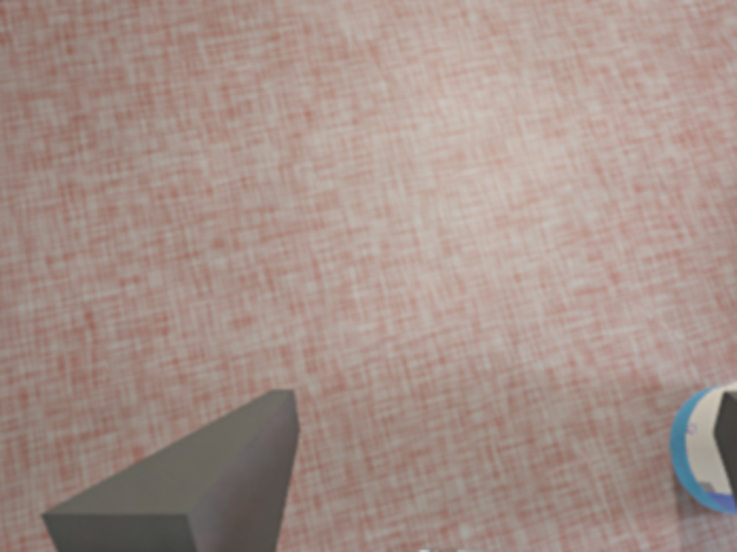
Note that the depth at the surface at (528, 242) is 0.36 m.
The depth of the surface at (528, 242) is 0.36 m.
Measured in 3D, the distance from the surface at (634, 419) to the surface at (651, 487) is 0.038 m.
